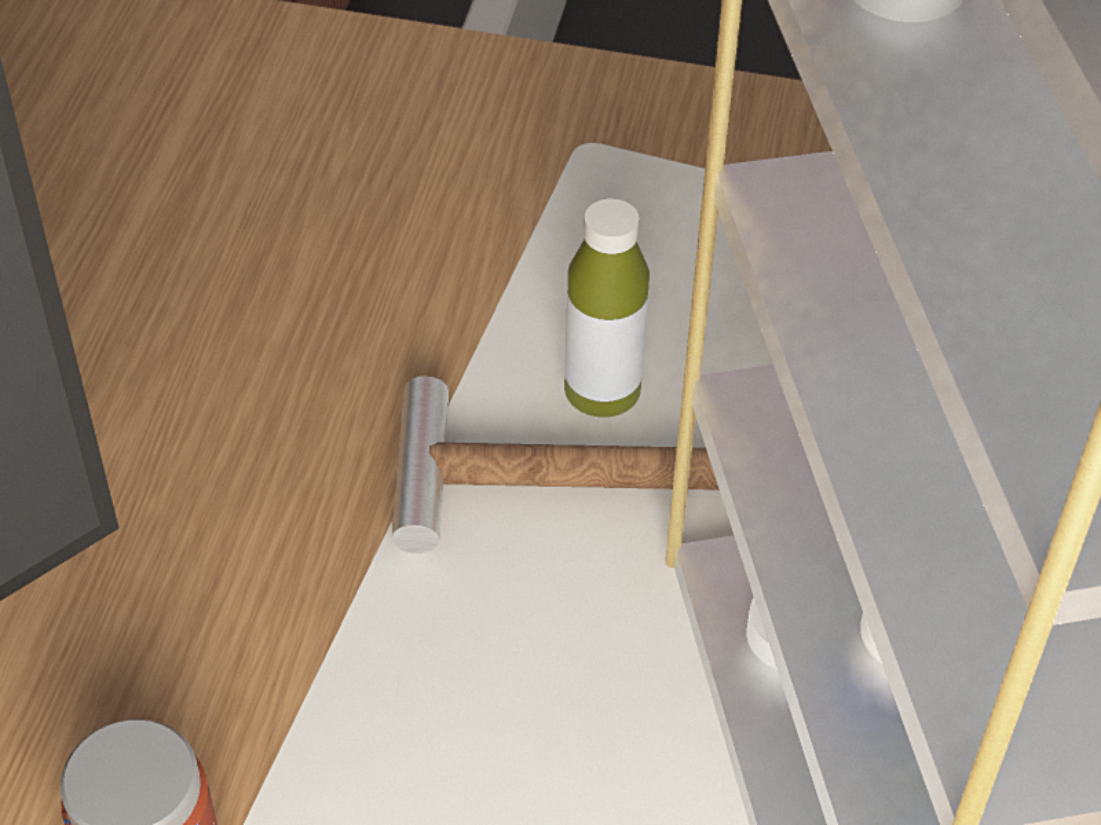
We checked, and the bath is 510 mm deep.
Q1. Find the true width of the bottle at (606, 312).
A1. The bottle at (606, 312): about 45 mm.

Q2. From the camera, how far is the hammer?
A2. Somewhere near 1134 mm.

